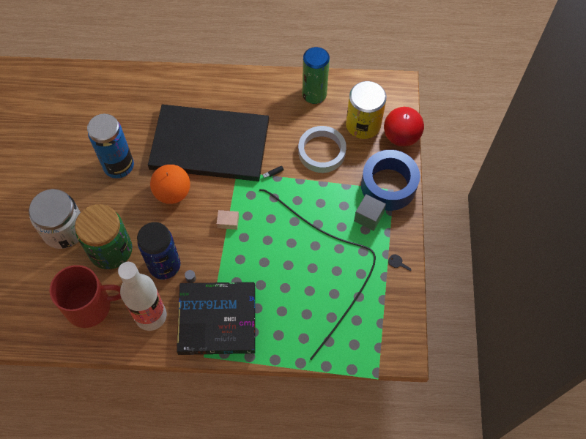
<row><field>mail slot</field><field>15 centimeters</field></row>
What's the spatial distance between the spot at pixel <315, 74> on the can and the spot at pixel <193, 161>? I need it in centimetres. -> 30 centimeters
